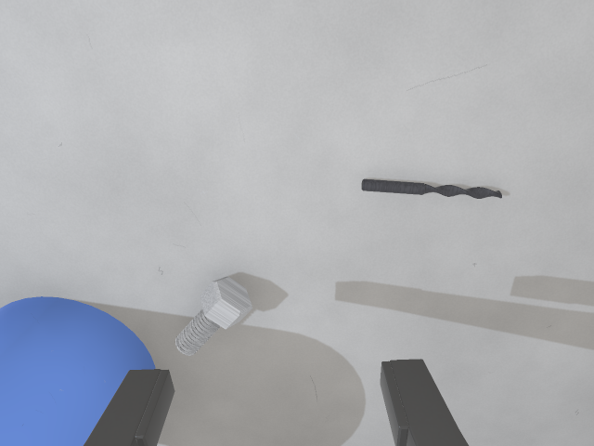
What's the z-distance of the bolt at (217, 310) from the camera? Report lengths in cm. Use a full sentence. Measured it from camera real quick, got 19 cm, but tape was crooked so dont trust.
The camera sees the bolt at (217, 310) at a depth of 15.5 centimeters.

